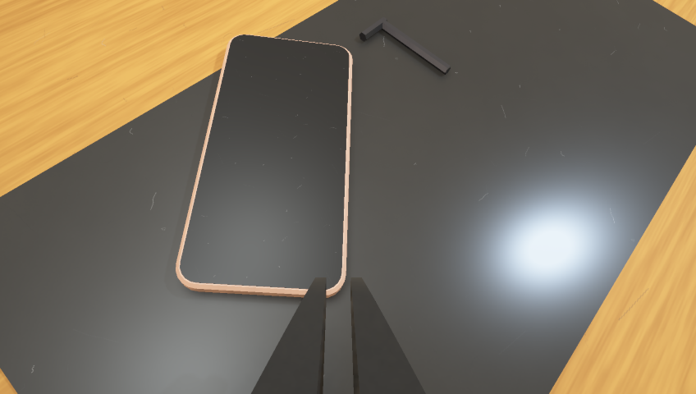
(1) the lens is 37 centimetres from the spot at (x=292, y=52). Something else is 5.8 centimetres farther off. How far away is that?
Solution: That comes to 42.8 centimetres.
